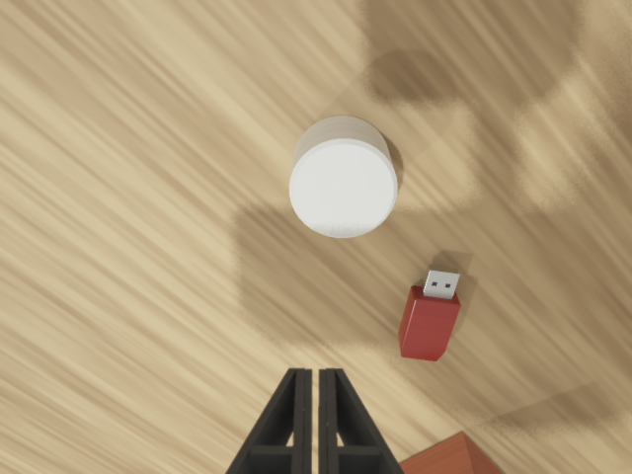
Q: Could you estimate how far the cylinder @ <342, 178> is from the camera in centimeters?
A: 16.9 centimeters
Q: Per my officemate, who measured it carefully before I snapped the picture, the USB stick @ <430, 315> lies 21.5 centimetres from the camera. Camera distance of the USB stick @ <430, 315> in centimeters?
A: 21.5 centimeters
